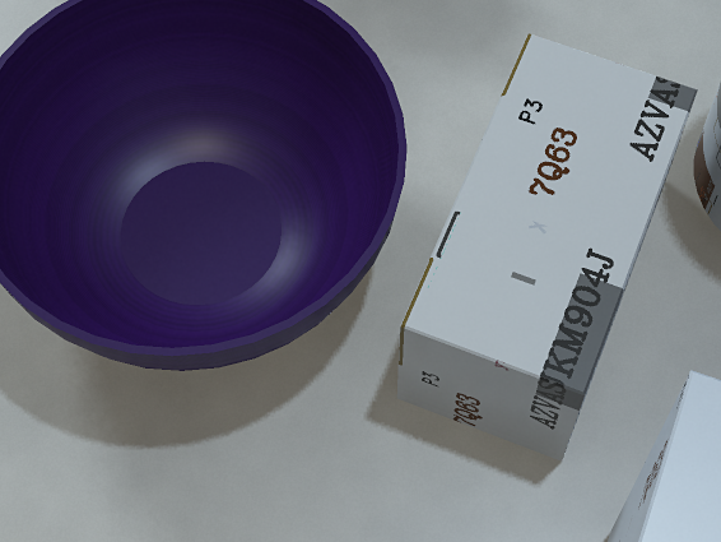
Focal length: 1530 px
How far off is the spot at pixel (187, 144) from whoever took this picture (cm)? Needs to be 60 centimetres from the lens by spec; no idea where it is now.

It's about 63 centimetres away.

